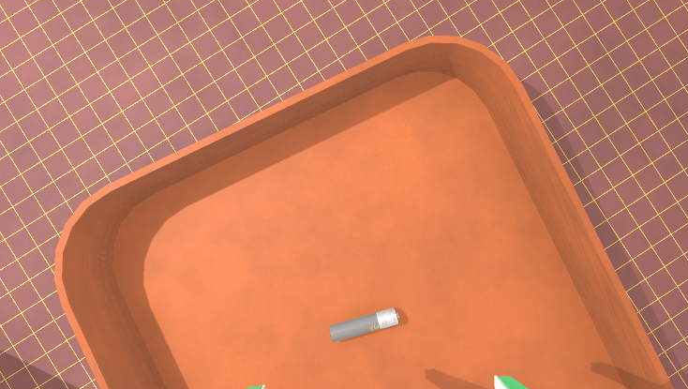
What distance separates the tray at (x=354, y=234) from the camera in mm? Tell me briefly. Estimated at 231 millimeters.
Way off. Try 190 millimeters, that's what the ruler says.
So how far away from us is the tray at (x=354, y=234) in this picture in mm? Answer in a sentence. The depth is 190 millimeters.
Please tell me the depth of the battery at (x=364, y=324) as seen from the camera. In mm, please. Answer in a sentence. That's 179 millimeters.
